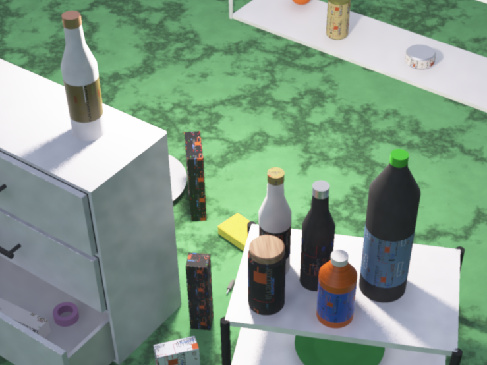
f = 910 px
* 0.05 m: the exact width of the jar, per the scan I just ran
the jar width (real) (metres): 0.05
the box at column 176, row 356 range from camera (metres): 1.36
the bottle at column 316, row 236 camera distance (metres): 1.24
